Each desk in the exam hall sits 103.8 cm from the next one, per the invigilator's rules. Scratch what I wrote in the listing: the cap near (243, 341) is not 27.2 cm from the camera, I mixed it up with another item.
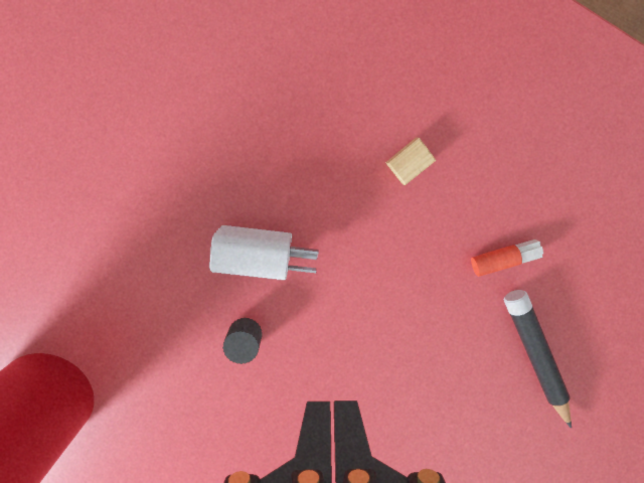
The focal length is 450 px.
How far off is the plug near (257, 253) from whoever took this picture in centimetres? 27.3
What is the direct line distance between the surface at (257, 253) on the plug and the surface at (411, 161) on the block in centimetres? 11.4
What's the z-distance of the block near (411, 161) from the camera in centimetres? 28.7
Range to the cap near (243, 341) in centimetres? 30.2
